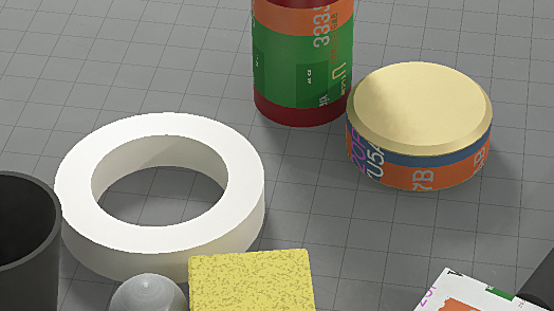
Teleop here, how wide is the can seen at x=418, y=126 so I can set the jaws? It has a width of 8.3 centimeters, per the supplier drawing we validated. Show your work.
Physical size ≈ 8.3 cm (given)
There's nothing to calculate: the width is 8.3 cm.
